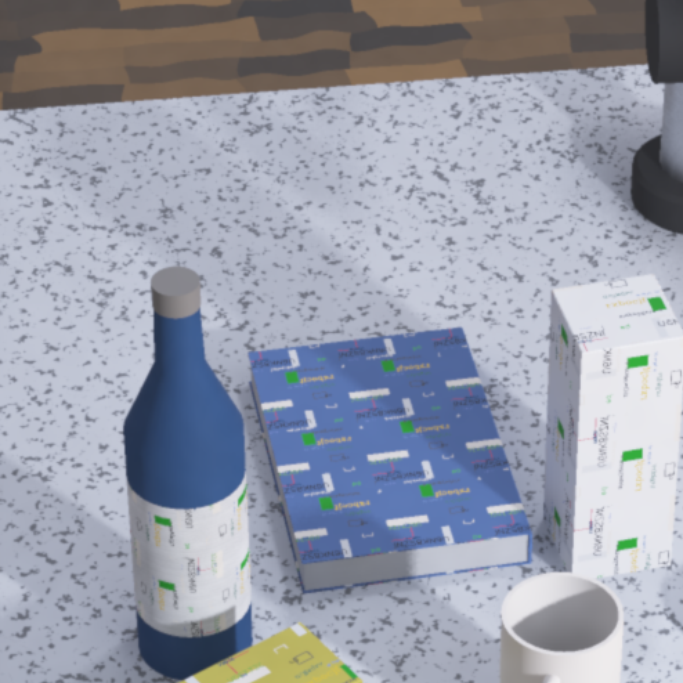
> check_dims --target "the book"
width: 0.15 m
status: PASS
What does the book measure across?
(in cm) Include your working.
Physical span = 15.0 cm (given)
There's nothing to calculate: the width is 15.0 cm.
